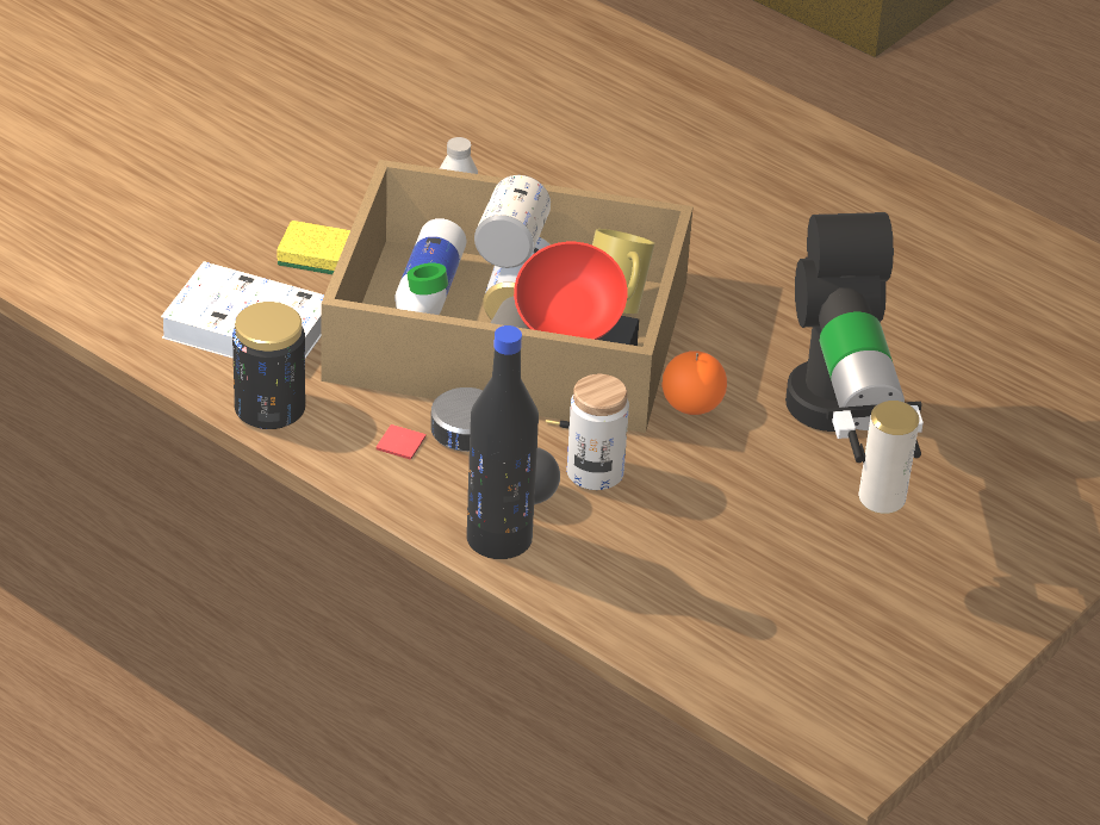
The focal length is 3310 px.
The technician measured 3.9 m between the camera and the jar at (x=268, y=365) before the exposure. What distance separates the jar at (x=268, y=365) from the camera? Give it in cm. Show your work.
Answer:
Distance = 390.0 cm (given)
No estimate is needed, so the answer is 390.0 cm.
